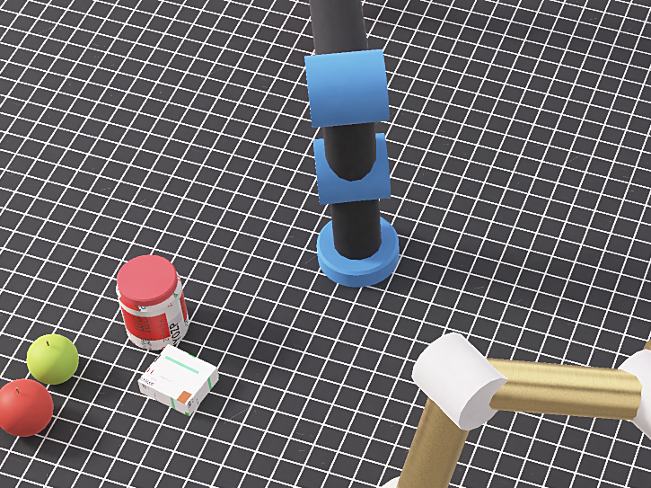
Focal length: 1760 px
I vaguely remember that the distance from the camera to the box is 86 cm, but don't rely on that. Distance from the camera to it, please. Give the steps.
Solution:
Real size: about 8.7 cm
Edges: (151, 366), (207, 394)
Size in the image = sqrt((207 - 151)^2 + (394 - 366)^2) = 63 px
Distance = focal length * real size / size in the image = 1760 * 8.7 / 63 = 243.0 cm
